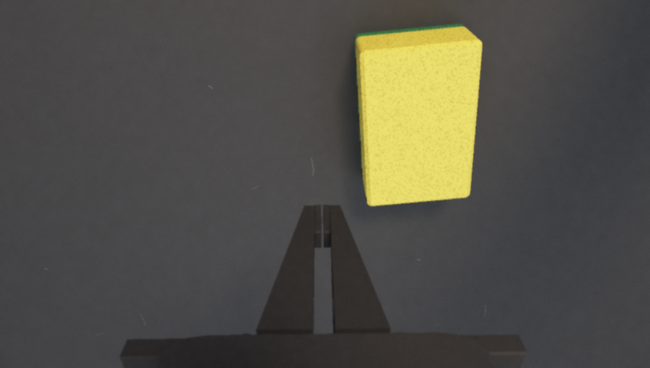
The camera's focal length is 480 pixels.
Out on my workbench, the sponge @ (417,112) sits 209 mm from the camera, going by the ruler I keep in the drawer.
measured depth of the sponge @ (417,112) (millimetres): 209
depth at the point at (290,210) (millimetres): 269
